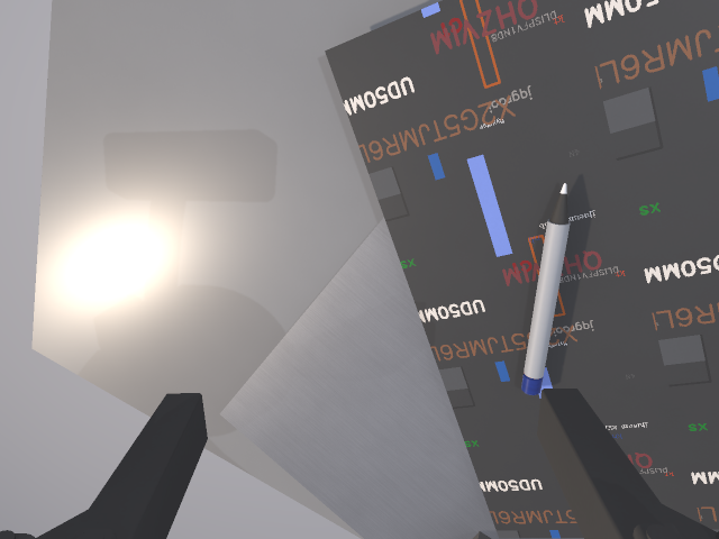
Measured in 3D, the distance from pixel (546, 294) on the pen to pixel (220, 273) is 166 millimeters.
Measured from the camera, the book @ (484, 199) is 226 millimeters away.
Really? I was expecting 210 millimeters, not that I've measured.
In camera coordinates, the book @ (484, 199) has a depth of 226 millimeters.
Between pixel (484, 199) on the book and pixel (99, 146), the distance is 200 millimeters.
